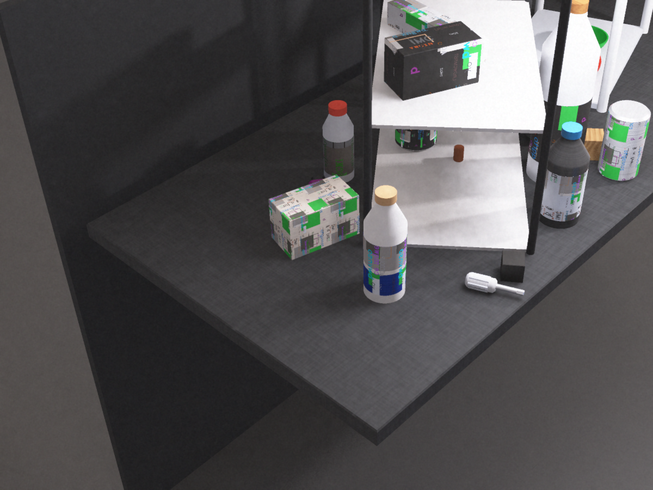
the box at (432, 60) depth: 1.3m
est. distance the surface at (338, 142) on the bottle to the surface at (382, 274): 0.3m
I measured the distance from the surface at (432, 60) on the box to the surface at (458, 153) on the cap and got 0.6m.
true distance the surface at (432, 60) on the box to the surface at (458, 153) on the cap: 0.6m
